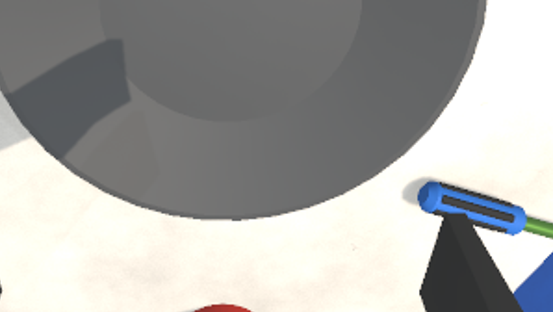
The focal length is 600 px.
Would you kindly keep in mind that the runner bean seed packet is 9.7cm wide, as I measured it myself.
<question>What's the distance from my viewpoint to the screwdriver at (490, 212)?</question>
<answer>Approx. 28.7cm.</answer>
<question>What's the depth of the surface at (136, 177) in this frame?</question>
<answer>Approx. 24.5cm.</answer>
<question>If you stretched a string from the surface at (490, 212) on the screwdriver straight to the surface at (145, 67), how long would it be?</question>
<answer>Approx. 17.1cm.</answer>
